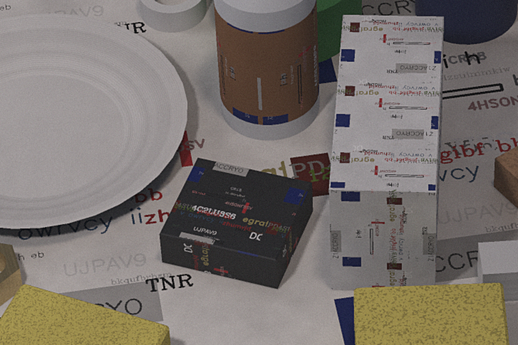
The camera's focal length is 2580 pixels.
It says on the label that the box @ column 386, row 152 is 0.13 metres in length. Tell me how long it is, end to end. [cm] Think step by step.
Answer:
Actual span ≈ 13.0 cm (your figure)
Answer: 13.0 cm
